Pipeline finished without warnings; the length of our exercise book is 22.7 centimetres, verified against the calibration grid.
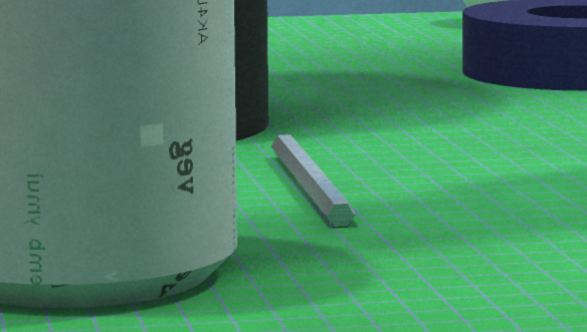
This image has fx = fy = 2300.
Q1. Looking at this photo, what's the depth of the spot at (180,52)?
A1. About 42.5 centimetres.

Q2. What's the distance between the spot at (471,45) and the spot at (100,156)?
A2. About 29.3 centimetres.

